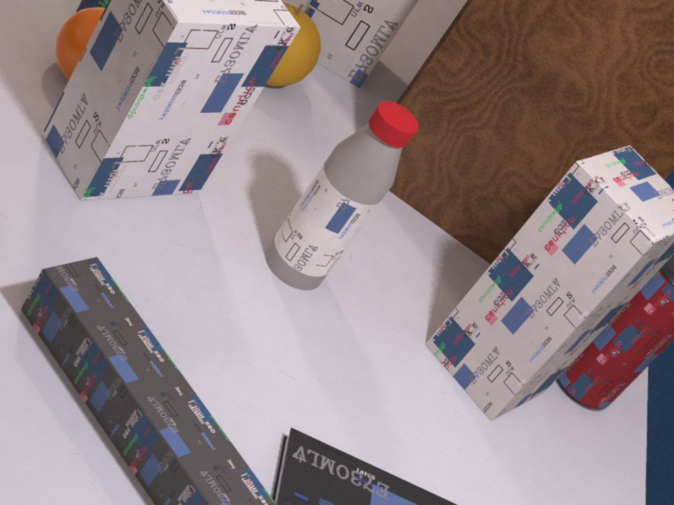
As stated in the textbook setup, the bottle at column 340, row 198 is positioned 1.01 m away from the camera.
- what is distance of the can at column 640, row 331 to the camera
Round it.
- 1.09 m
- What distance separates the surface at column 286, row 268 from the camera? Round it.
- 1.06 m
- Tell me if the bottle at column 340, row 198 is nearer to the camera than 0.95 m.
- no
